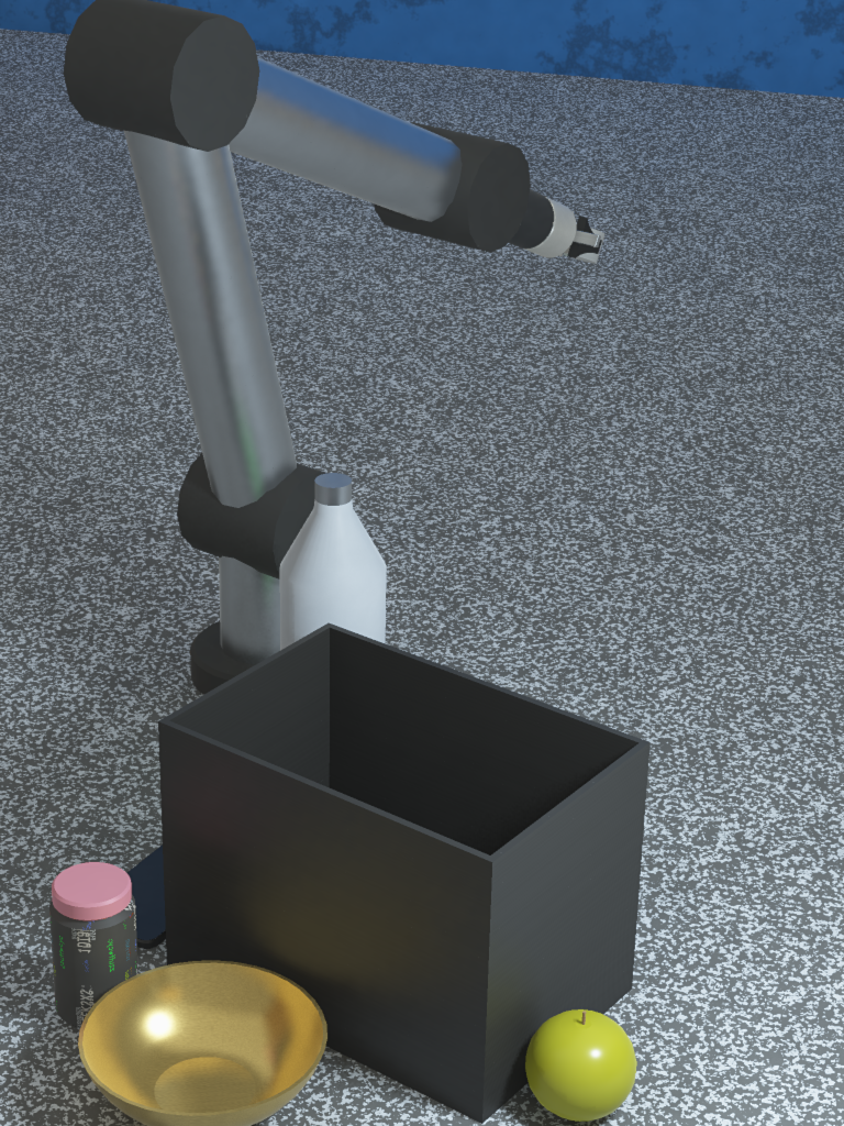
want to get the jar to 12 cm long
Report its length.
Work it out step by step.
Distance from the camera ≈ 168.7 cm
Edges: (89, 862), (98, 999)
Span in the image = √((98 − 89)² + (999 − 862)²) = 137 px
Focal length ≈ 2290 px
True span = distance from the camera × span in the image / focal length = 168.7 × 137 / 2290 = 10.1 cm
